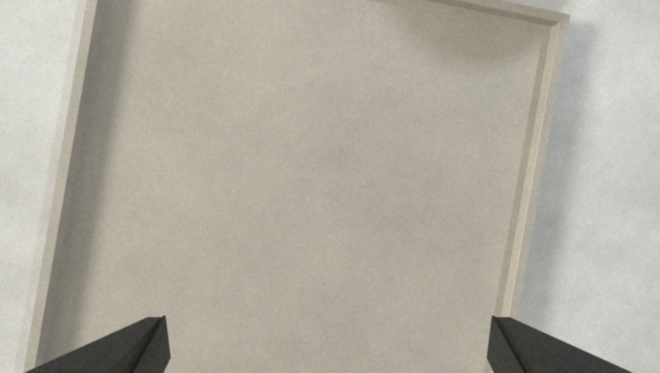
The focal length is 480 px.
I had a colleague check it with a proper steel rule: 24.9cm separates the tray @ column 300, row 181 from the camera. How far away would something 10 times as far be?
Going by the figure you gave, it's 249cm.
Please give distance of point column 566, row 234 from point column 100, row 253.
24.5cm
